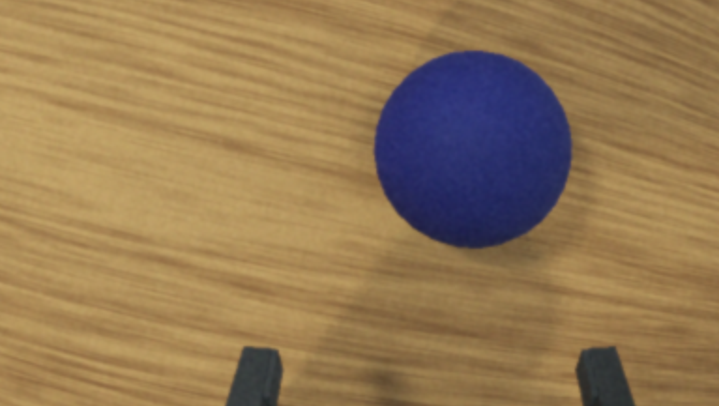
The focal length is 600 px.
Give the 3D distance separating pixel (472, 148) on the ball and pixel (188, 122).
0.111 m
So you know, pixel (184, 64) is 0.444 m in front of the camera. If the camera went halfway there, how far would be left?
0.222 m
